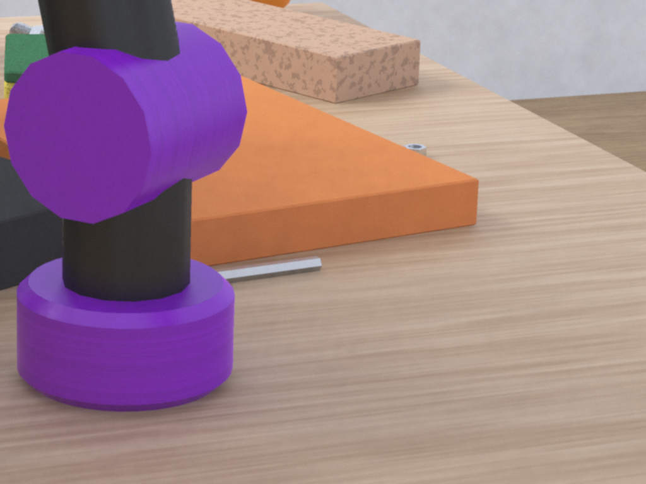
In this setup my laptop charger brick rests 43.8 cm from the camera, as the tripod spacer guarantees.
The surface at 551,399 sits 76.9 cm from the camera.
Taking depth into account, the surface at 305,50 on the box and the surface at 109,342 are 45.3 cm apart.
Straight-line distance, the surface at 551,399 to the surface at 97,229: 16.8 cm.
